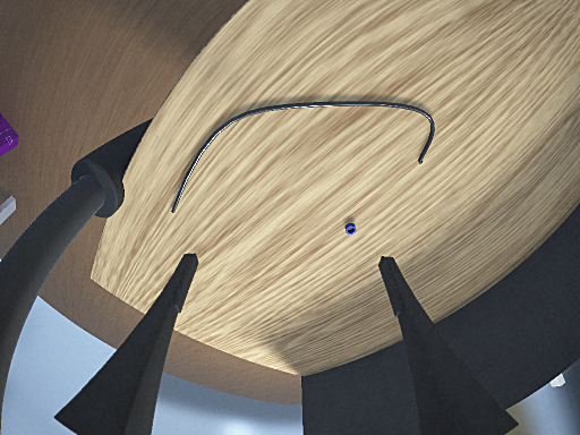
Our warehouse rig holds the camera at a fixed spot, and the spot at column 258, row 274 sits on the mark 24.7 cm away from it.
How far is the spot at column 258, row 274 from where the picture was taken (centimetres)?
24.7 cm
